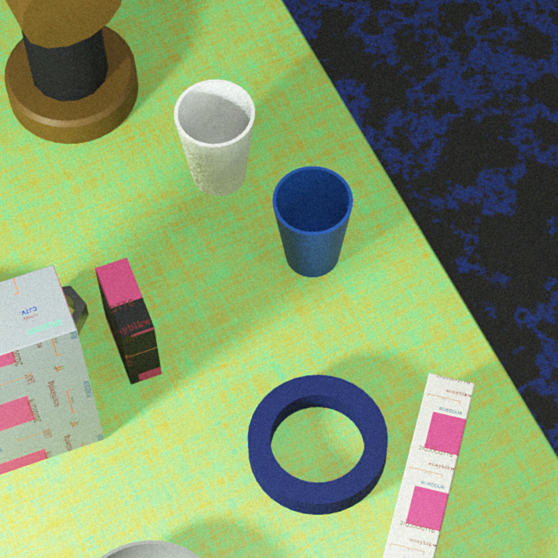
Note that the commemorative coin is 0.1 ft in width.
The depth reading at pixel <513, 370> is 8 ft.
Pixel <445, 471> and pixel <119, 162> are 1.4 ft apart.
